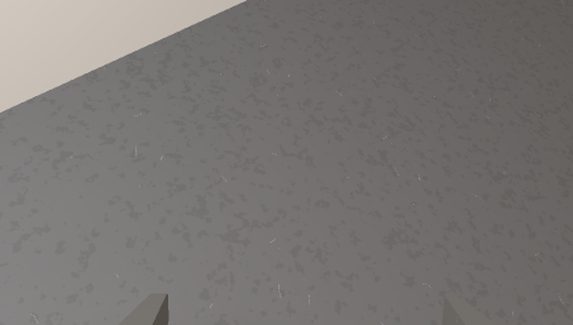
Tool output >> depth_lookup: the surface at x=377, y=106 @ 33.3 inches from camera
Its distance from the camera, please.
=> 33.3 inches
